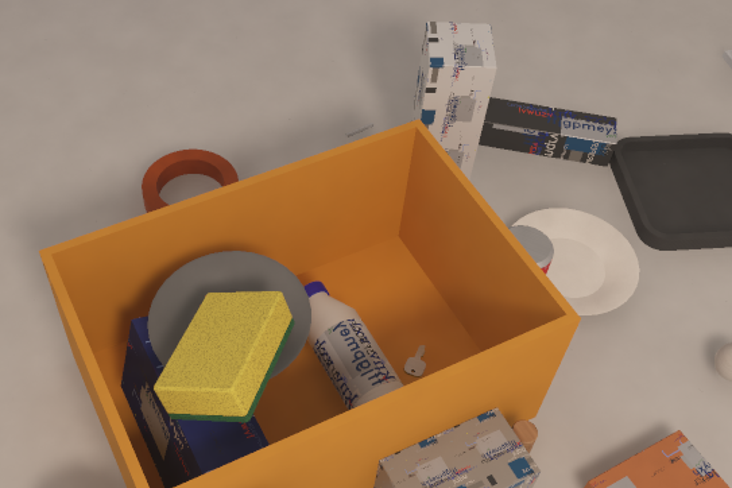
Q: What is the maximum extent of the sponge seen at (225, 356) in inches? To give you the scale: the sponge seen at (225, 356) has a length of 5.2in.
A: 5.2in
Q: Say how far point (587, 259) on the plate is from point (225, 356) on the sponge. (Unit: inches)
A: 21in
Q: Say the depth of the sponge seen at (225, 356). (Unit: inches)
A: 31.7in
